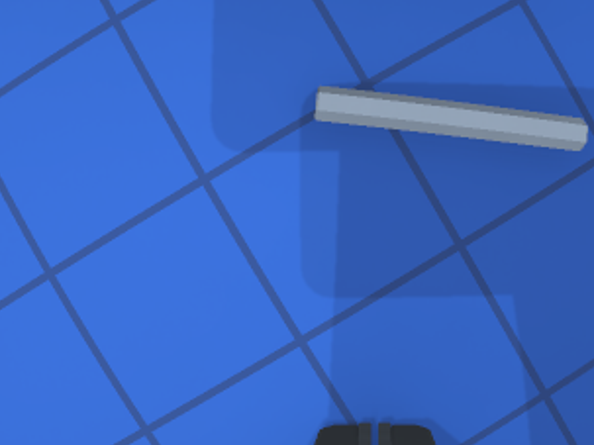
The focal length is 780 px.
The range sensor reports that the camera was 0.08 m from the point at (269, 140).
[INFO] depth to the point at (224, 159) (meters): 0.08
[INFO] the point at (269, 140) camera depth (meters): 0.08
